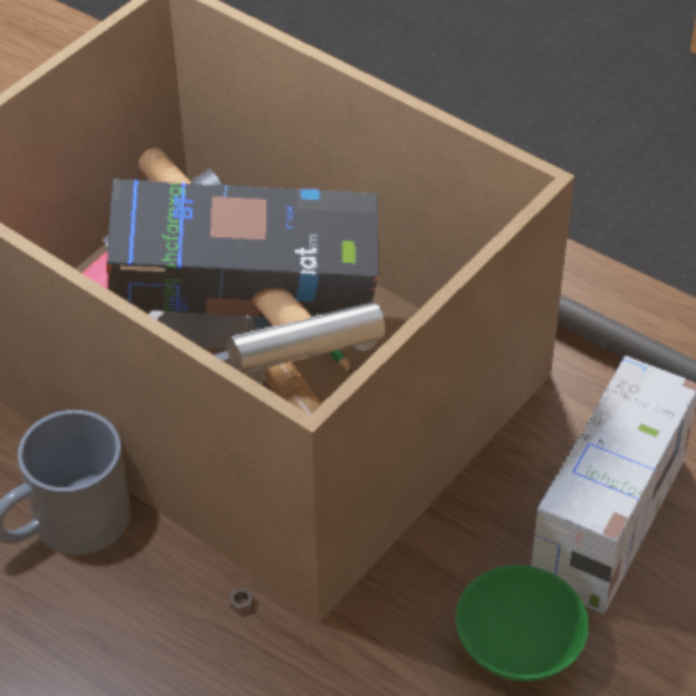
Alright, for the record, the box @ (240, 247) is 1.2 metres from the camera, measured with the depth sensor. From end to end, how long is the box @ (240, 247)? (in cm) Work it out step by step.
Distance = 120.0 cm (your figure)
Edge pixels: (109, 243), (376, 258)
Size in the image = √((376 − 109)² + (258 − 243)²) = 267 px
Focal length ≈ 1720 px
Real size = distance × size in the image / focal length = 120.0 × 267 / 1720 = 18.6 cm
